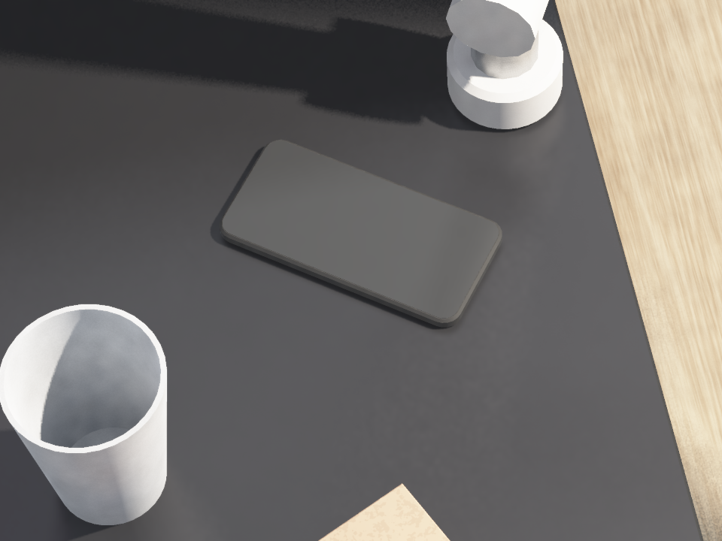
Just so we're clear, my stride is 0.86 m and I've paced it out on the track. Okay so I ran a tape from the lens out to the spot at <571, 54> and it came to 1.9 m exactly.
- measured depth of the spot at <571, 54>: 1.9 m
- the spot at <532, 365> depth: 1.1 m
